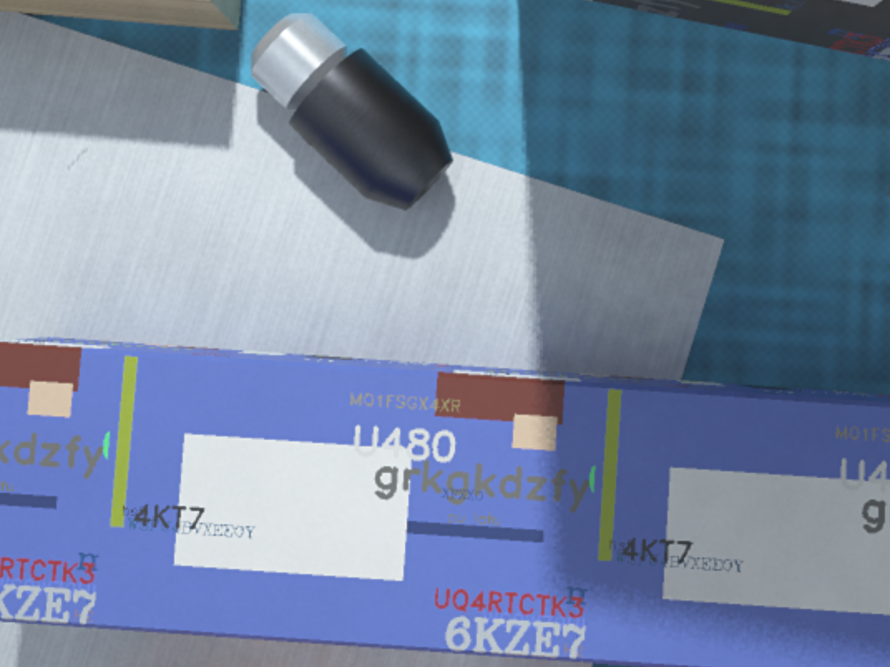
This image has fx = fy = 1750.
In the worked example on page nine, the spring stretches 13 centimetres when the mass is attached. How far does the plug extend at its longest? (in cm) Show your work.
Depth ≈ 31.8 cm
Endpoints: (268, 31), (430, 186)
Span in pixels = √((430 - 268)² + (186 - 31)²) = 224 px
True span = depth · span in pixels / focal length = 31.8 · 224 / 1750 = 4.1 cm
